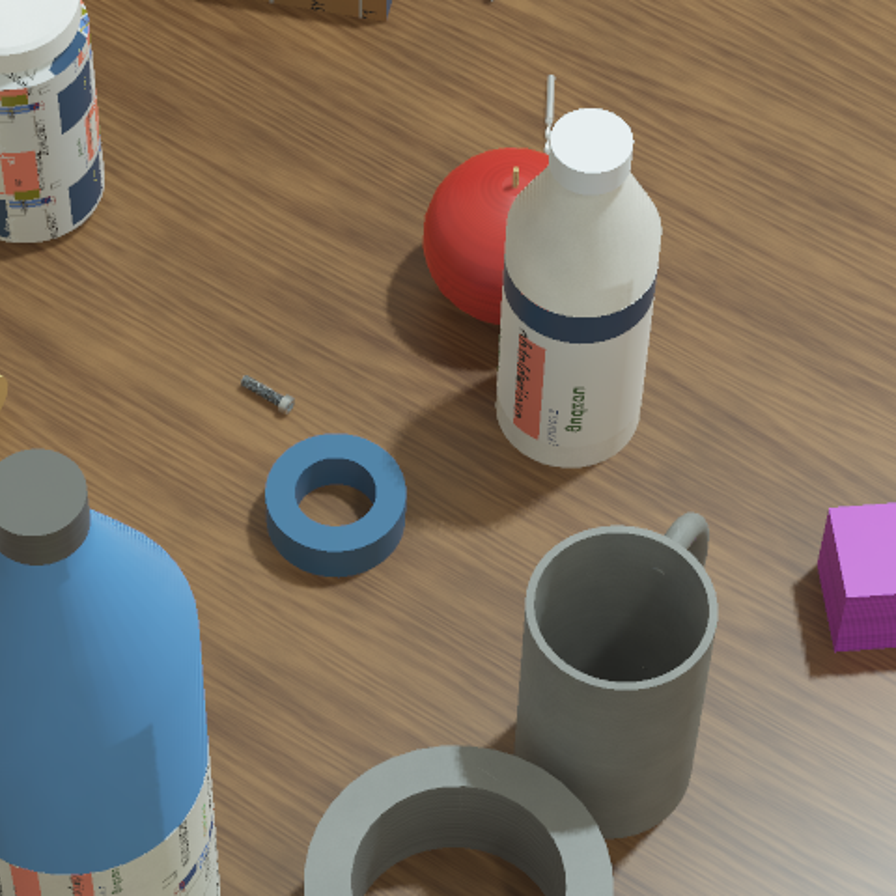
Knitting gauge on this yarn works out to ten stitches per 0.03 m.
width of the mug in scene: 0.06 m.
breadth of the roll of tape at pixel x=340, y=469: 0.05 m.
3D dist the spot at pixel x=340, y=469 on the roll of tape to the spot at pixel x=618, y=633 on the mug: 0.14 m.
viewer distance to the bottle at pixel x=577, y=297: 1.24 m.
